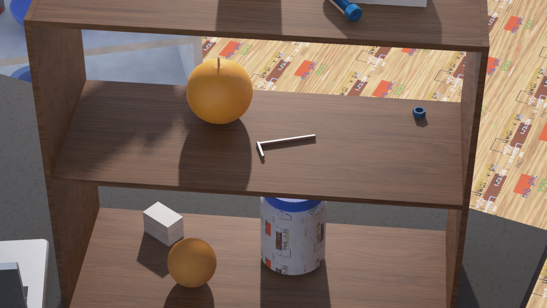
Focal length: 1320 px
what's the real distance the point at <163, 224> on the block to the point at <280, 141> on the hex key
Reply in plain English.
Straight line: 0.7 feet.

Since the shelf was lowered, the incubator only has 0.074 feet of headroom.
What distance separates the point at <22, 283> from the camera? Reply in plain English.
It's about 5 feet away.

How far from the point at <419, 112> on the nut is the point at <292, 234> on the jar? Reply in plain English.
Approximately 0.6 feet.

